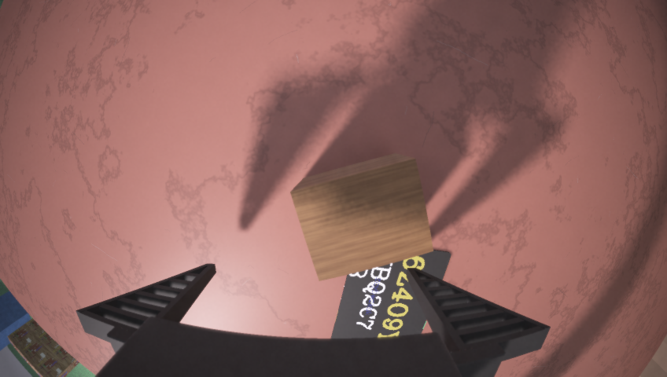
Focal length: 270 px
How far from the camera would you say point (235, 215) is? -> Approx. 13.3 cm.
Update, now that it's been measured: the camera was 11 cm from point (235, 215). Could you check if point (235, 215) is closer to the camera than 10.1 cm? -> No.
